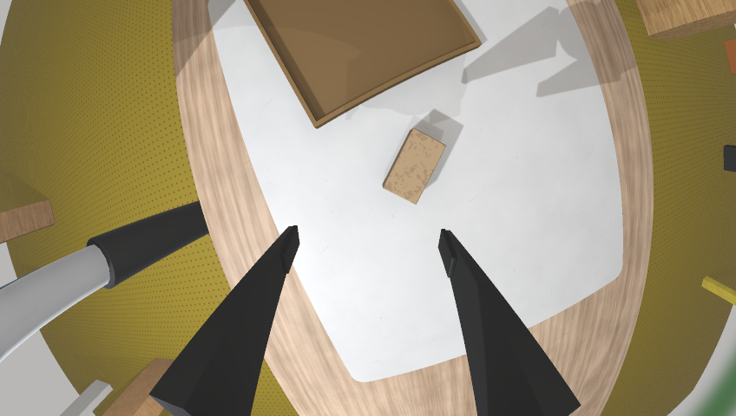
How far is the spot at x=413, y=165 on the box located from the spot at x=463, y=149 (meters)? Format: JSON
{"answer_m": 0.065}

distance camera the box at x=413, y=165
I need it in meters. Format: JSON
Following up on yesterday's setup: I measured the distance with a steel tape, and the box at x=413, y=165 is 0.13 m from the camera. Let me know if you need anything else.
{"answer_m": 0.13}

